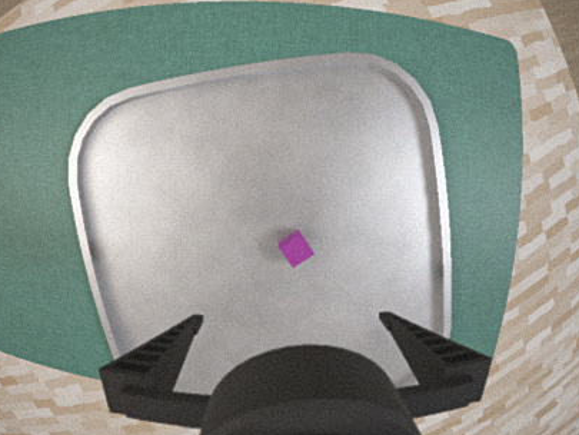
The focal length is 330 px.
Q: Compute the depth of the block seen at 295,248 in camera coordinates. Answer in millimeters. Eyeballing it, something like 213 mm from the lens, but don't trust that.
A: 239 mm.
